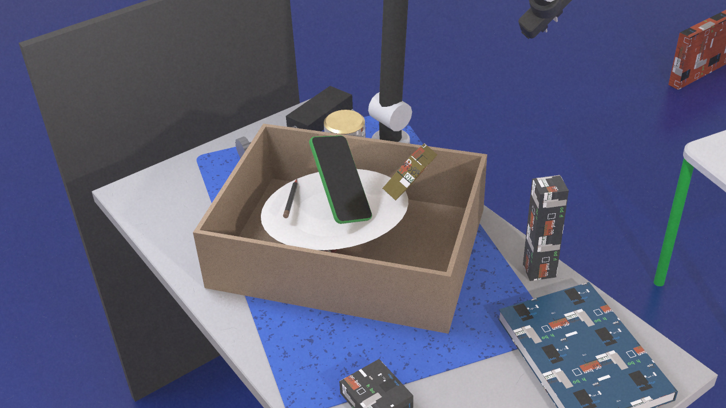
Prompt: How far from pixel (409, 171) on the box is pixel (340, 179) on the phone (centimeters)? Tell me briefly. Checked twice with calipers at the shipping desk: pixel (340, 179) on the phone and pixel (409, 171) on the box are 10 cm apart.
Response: That's given as 10 cm.

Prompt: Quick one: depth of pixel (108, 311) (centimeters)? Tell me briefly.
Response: Depth: 178 cm.

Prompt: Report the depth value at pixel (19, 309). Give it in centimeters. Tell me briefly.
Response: It's 219 cm away.

